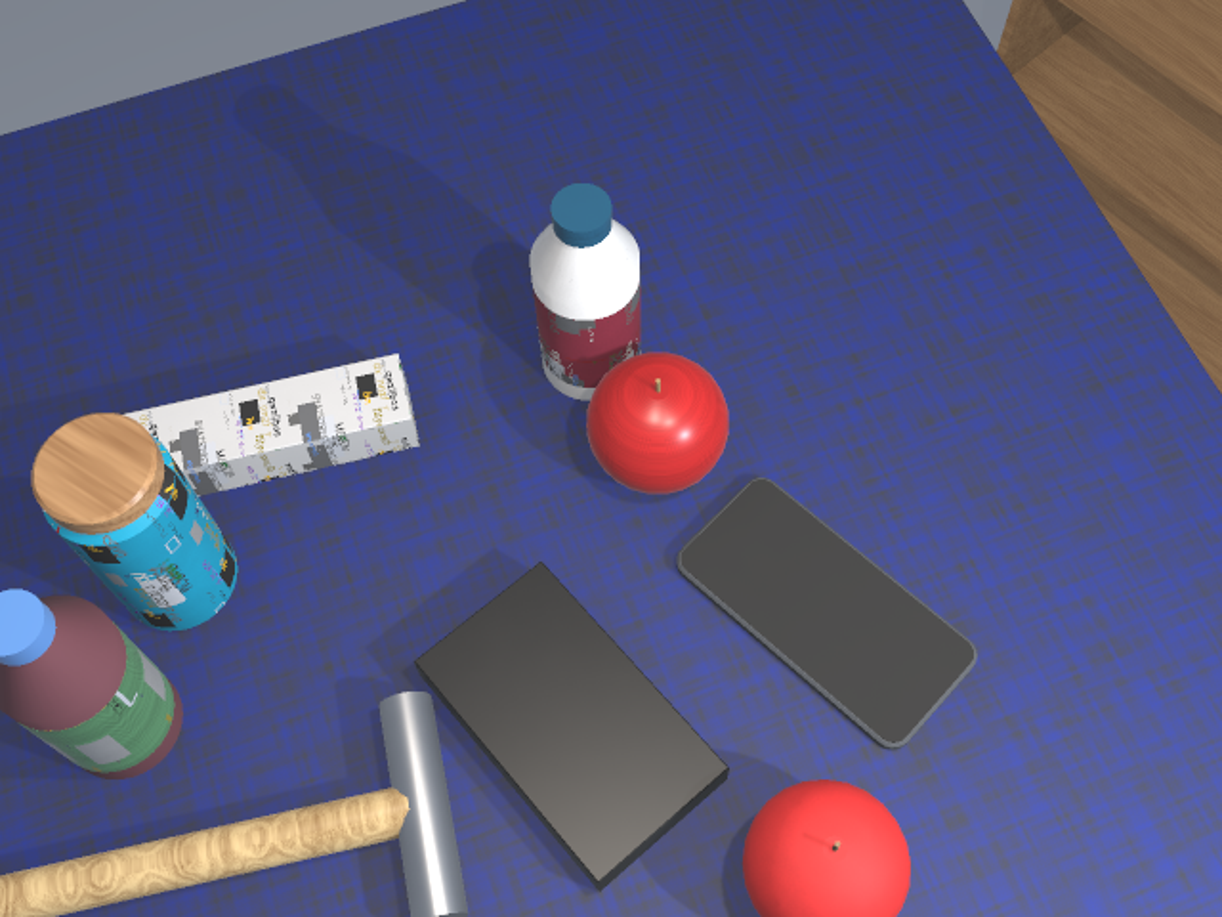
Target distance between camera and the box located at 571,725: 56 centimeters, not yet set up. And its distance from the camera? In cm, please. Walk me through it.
Actual size ≈ 14.7 cm
Endpoints: (475, 613), (666, 832)
Size in the image = √((666 − 475)² + (832 − 613)²) = 291 px
Focal length ≈ 1410 px
Depth = focal length × actual size ÷ size in the image = 1410 × 14.7 ÷ 291 = 71.2 cm
